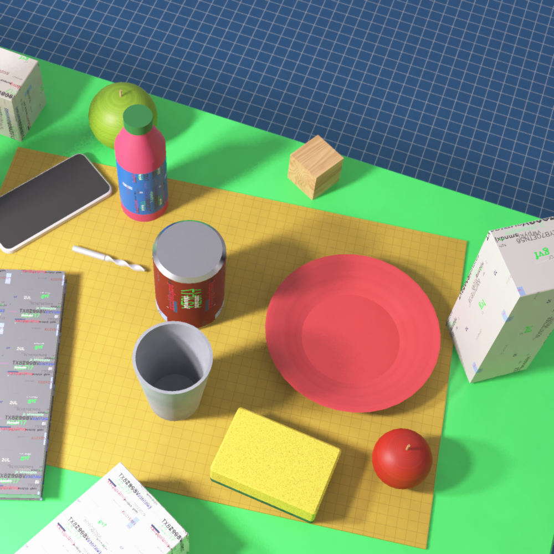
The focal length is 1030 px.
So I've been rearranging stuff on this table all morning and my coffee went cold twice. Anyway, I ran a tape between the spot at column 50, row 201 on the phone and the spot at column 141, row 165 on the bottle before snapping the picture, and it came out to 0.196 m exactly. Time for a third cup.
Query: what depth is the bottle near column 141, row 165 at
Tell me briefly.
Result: It's 1.411 m away.
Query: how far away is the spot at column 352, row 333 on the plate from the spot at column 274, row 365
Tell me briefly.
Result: 0.122 m
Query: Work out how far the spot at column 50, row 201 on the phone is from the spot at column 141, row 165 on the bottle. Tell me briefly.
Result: I get 0.196 m.
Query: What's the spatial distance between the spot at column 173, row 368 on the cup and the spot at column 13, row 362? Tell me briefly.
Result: 0.214 m
